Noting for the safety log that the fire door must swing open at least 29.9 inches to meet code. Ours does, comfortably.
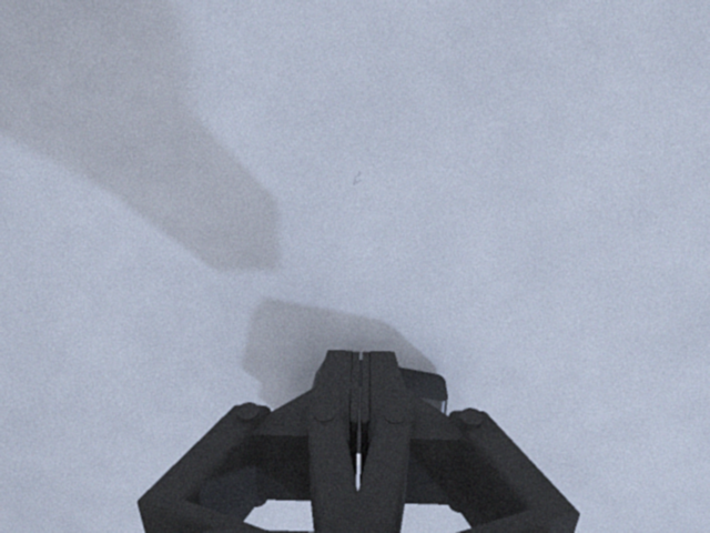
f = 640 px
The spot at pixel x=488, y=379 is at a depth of 6.9 inches.
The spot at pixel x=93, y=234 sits 5.9 inches from the camera.
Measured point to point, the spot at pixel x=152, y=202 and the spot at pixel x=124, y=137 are 0.6 inches apart.
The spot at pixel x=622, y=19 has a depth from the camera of 4.8 inches.
